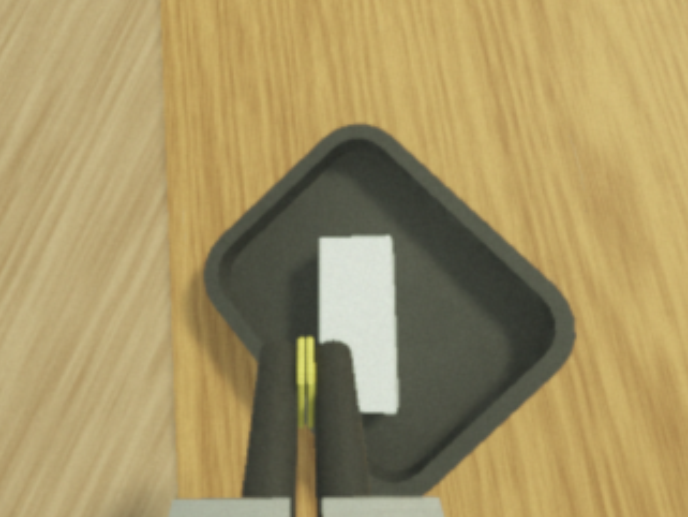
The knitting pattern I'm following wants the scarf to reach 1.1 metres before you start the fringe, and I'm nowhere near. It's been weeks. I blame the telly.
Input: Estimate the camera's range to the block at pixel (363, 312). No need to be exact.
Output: ~0.21 metres
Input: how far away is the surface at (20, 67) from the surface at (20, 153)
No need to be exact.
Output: ~0.06 metres
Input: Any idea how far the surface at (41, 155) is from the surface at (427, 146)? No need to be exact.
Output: ~0.23 metres
